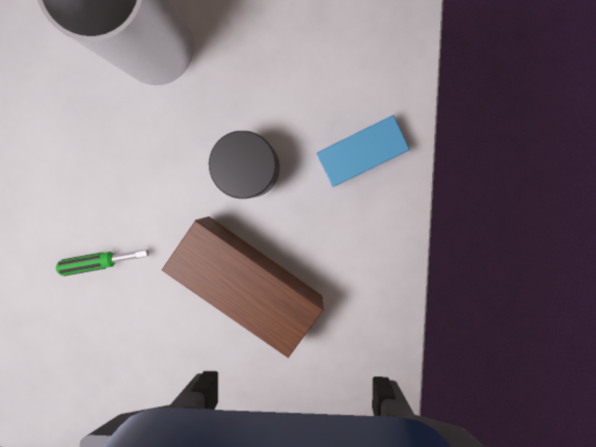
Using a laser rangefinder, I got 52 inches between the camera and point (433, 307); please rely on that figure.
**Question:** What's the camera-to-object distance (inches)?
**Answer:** 52 inches.

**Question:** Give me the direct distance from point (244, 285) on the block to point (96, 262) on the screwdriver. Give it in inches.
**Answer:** 5.9 inches.

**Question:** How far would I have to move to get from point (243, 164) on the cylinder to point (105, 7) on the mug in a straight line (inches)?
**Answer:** 6.9 inches.

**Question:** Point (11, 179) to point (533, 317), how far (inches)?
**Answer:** 57 inches.

